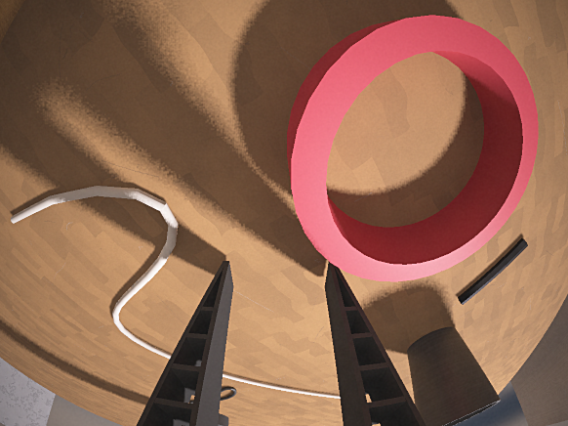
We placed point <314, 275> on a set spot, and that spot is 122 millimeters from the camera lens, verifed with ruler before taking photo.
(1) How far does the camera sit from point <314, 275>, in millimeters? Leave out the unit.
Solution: 122
